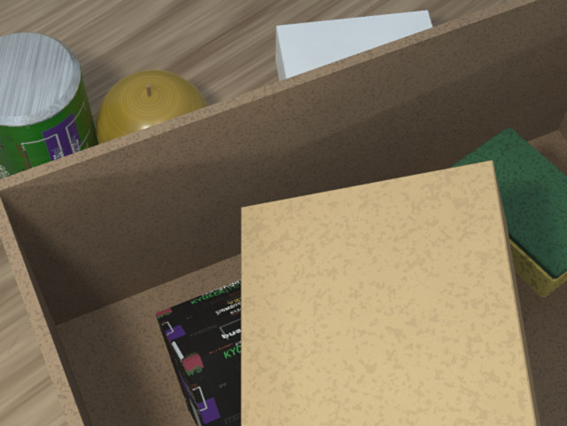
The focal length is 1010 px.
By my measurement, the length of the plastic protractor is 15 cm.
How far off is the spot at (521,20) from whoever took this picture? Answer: 60.1 cm
